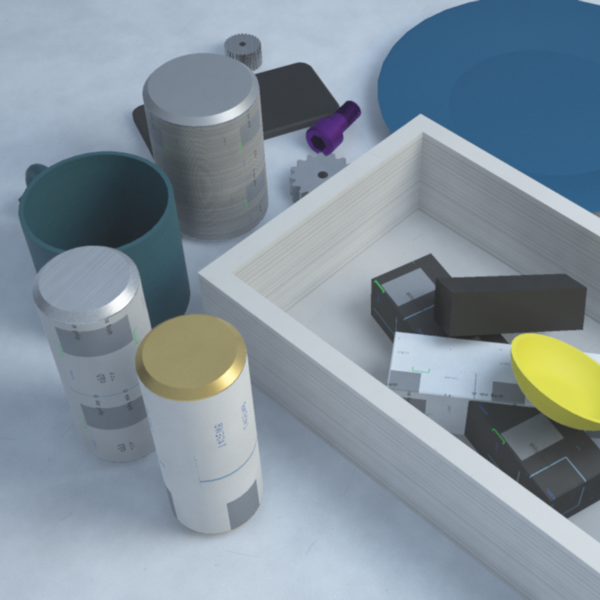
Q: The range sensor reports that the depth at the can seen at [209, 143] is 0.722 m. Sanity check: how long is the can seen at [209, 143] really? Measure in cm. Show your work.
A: Depth: about 72.2 cm (as stated)
Edges: (194, 53), (225, 239)
Span in the image = sqrt((225 - 194)^2 + (239 - 53)^2) = 189 px
Focal length: about 1080 px
Physical span = depth * span in the image / focal length = 72.2 * 189 / 1080 = 12.6 cm
